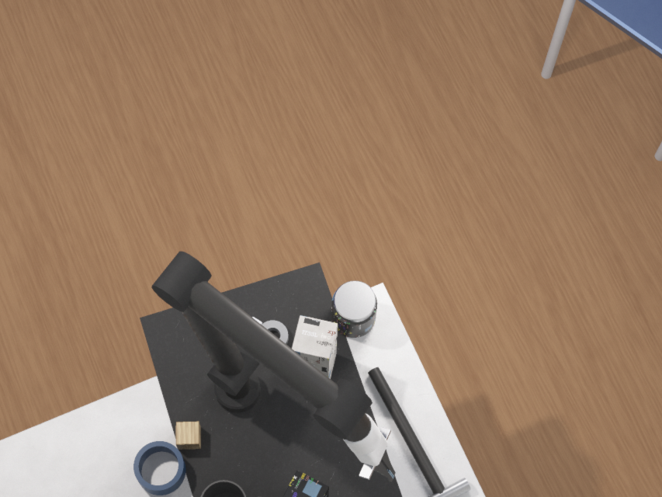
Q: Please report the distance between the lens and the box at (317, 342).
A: Approx. 2.56 m
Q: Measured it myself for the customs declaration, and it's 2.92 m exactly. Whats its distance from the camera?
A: 2.92 m
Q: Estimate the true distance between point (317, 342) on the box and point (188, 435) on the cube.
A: Approx. 0.37 m
